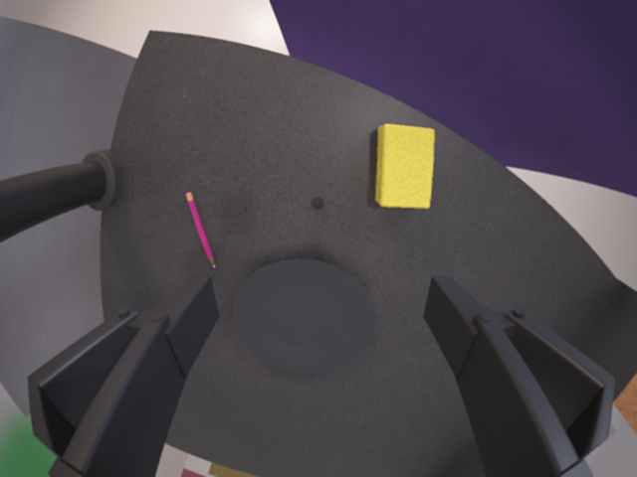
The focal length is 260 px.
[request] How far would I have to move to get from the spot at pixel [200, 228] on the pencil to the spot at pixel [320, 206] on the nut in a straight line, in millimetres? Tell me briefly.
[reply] It comes to 155 millimetres.
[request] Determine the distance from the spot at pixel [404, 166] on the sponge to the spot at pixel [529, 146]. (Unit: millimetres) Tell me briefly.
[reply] 826 millimetres or so.
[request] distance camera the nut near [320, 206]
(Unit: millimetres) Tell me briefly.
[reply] Around 298 millimetres.
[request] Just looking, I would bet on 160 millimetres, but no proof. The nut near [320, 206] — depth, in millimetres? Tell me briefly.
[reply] Somewhere near 298 millimetres.
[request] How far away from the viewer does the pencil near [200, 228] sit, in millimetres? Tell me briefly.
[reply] It's about 309 millimetres away.
